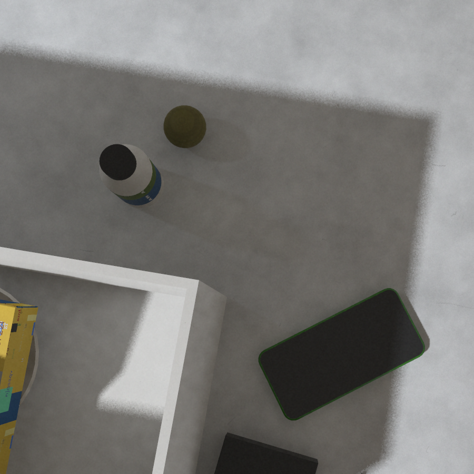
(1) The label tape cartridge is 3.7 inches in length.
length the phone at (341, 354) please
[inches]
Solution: Roughly 6 inches.
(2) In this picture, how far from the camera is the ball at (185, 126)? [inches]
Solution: Its depth is about 26.7 inches.
